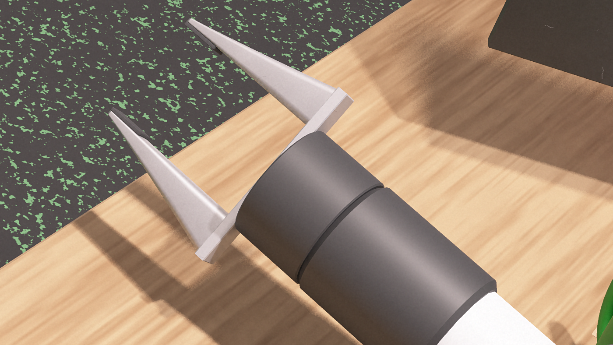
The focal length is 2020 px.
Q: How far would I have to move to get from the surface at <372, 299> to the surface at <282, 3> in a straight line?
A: 2036 millimeters
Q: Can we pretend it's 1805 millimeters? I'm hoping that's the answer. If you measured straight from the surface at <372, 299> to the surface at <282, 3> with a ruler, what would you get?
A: 2036 millimeters
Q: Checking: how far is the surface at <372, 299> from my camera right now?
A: 918 millimeters
